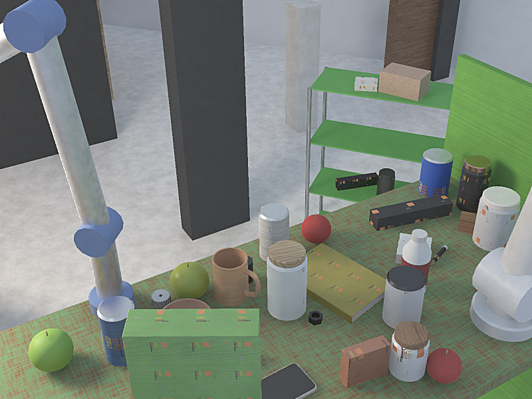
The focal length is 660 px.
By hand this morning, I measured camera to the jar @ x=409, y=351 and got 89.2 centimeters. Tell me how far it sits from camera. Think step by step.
Depth = 89.2 cm (your figure)
Answer: 89.2 cm
